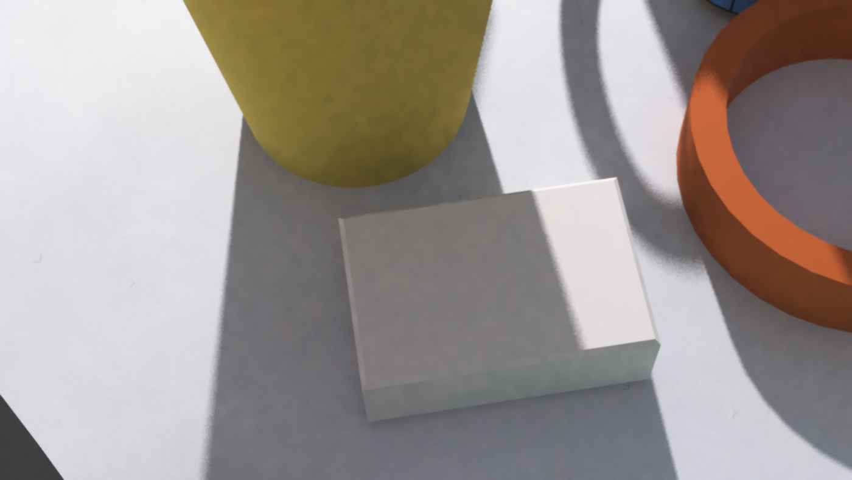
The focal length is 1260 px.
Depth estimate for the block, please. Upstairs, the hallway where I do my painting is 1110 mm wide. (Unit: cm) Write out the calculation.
Actual size ≈ 6.9 cm
Edges: (352, 320), (642, 276)
Size in pixels = sqrt((642 - 352)^2 + (320 - 276)^2) = 293 px
Distance from the camera = focal length * actual size / size in pixels = 1260 * 6.9 / 293 = 29.7 cm
